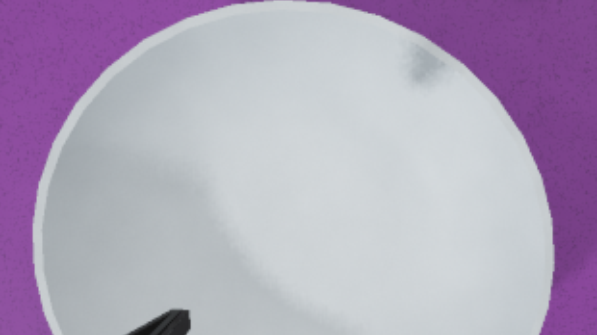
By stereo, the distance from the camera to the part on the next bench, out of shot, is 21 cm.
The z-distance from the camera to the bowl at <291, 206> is 20 cm.
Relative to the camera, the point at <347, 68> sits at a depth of 17 cm.
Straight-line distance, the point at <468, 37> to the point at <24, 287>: 21 cm.
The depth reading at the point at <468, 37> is 17 cm.
